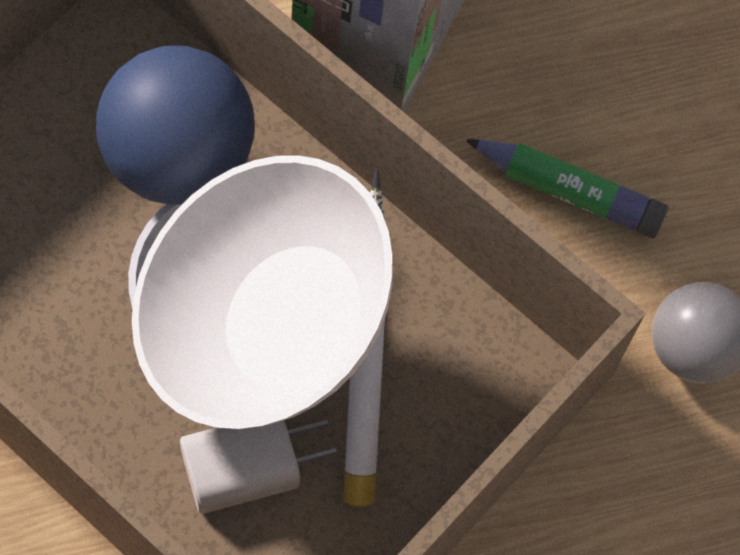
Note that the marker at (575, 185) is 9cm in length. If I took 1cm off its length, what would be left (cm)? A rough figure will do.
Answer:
8
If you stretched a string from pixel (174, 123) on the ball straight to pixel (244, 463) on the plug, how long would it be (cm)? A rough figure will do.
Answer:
14
